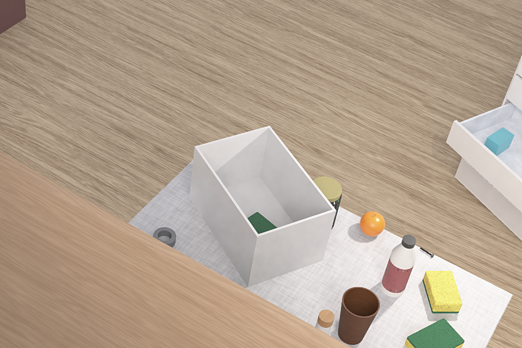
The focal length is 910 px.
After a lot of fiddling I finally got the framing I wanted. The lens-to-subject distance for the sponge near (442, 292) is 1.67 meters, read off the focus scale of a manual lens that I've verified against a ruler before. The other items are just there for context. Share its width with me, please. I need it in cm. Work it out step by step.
Distance from the camera = 167.0 cm (from the question)
Edge pixels: (427, 296), (456, 287)
Span in the image = √((456 − 427)² + (296 − 287)²) = 30 px
Physical span = distance from the camera × span in the image / focal length = 167.0 × 30 / 910 = 5.5 cm
